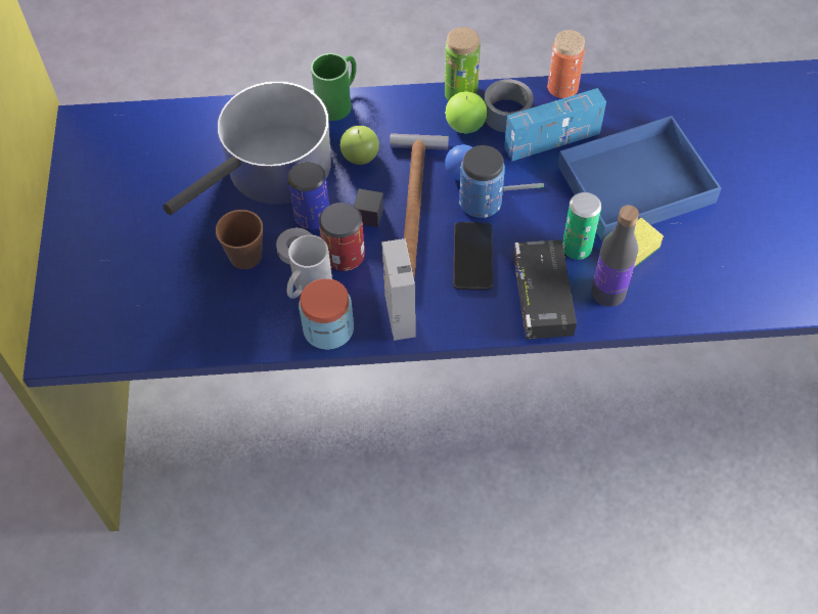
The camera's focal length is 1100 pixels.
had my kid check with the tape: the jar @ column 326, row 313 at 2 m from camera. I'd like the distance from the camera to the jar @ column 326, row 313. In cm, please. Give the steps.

Distance from the camera ~ 200.0 cm (from the question)
Answer: 200.0 cm
